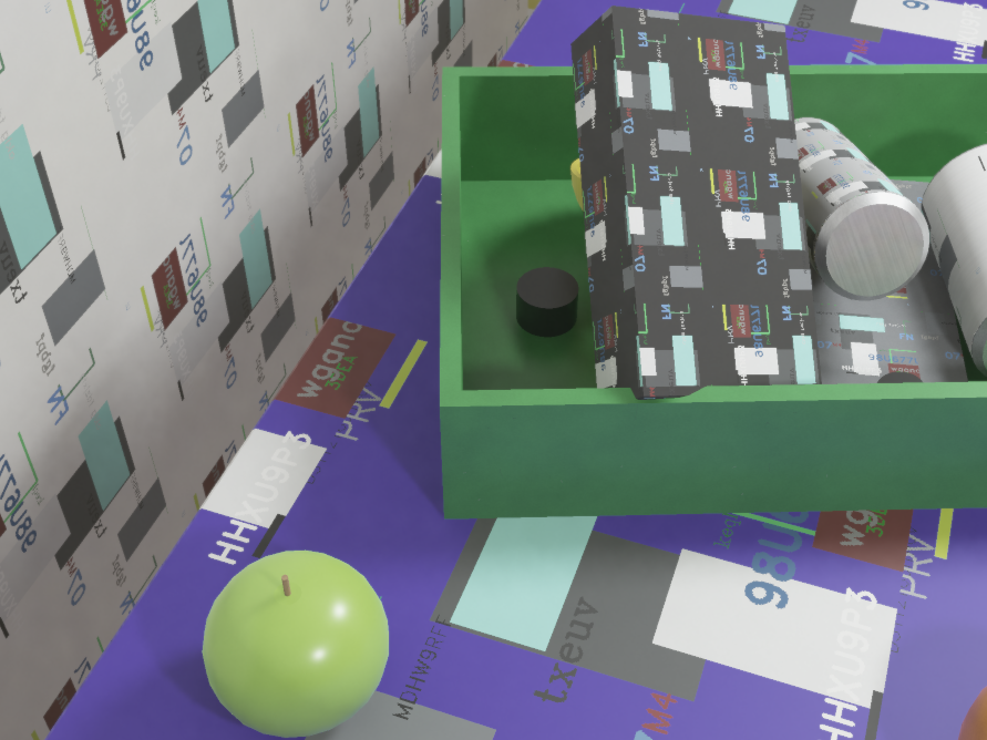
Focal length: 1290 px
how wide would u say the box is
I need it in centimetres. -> 9.9 cm
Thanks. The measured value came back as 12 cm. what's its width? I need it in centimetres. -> 12 cm
